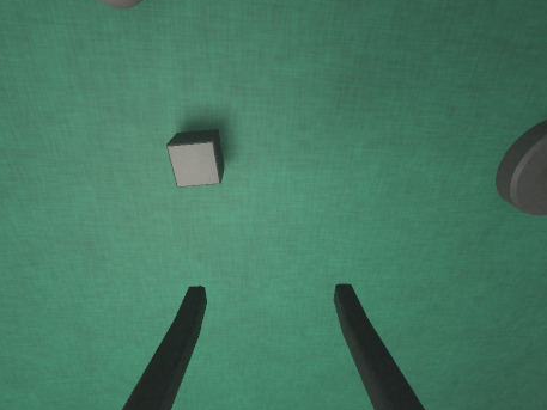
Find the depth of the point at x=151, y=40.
0.197 m.
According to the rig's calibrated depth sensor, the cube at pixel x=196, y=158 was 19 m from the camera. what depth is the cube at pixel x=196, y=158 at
That 19 m doesn't fit this picture. I'd estimate 0.206 m.
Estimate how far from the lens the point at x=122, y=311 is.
0.325 m.
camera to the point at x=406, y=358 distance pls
0.401 m.
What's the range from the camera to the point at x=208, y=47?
0.201 m.
